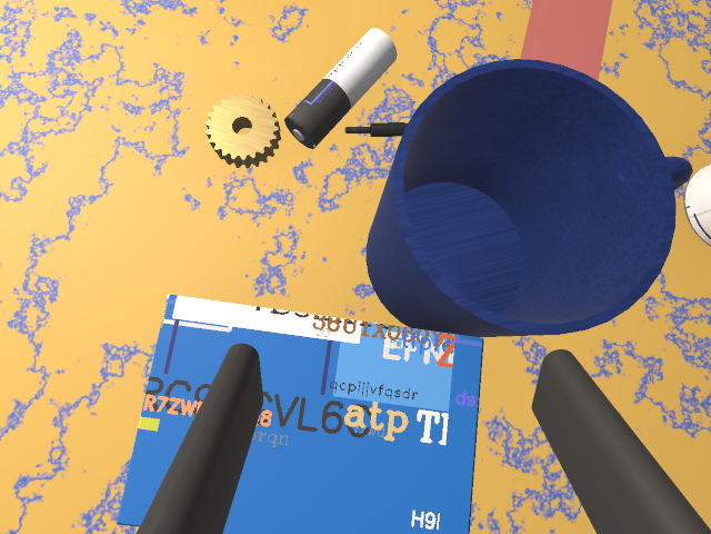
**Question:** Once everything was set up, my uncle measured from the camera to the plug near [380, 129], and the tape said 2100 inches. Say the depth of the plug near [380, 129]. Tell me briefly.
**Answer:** About 8.7 inches, going by the photo. Is 2100 inches a typo?

